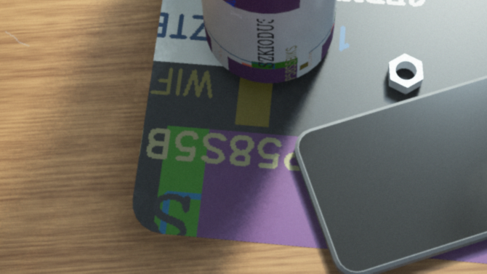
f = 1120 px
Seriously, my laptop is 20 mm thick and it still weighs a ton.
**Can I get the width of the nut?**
17 mm.

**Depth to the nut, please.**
562 mm.

